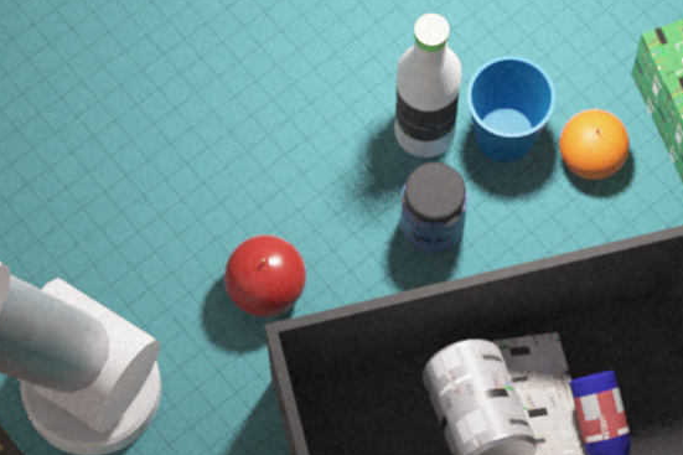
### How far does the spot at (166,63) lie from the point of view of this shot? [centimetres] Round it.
241

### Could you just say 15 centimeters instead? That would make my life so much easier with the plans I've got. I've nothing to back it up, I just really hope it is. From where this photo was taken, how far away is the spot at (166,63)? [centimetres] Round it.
241

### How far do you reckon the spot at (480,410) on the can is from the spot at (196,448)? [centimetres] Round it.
30

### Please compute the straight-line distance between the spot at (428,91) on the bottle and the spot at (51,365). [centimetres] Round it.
47

